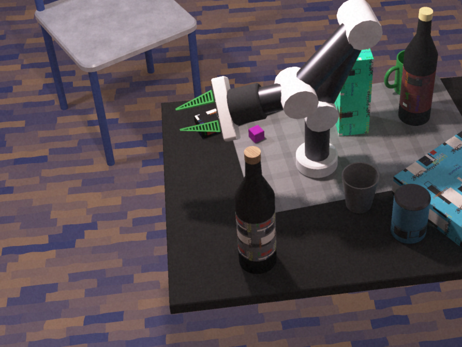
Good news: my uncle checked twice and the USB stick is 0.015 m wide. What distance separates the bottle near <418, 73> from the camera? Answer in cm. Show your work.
Real size ≈ 7.4 cm
Endpoints: (403, 64), (436, 68)
Apparent size = √((436 - 403)² + (68 - 64)²) = 33 px
Focal length ≈ 890 px
Depth = focal length · real size / apparent size = 890 · 7.4 / 33 = 199.6 cm
